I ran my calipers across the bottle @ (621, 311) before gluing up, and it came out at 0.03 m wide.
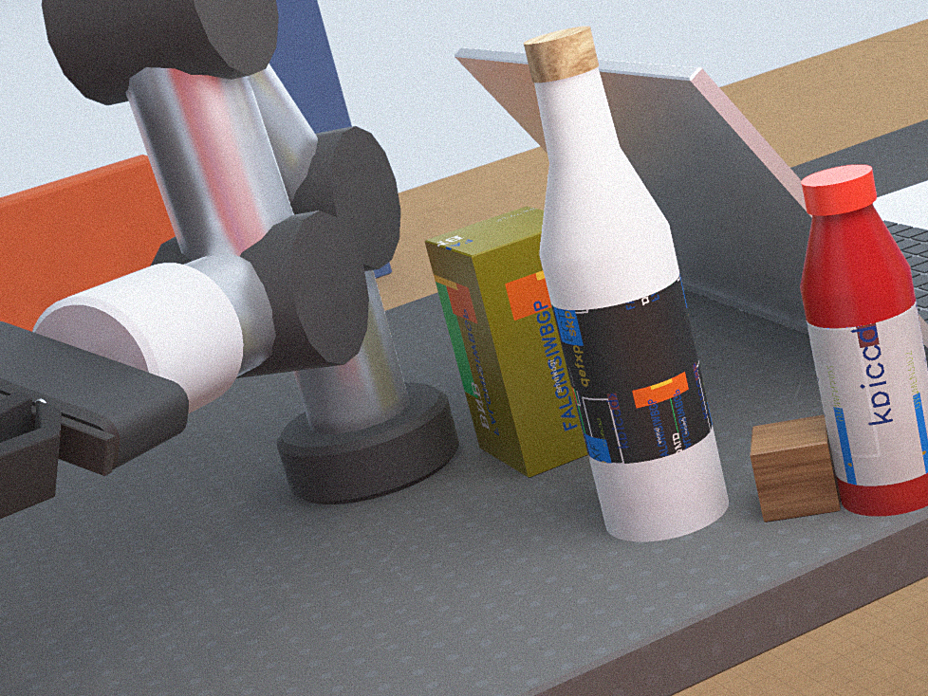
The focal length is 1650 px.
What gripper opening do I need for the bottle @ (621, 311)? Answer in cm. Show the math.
Real size = 3.0 cm (from the question)
So the width is 3.0 cm.
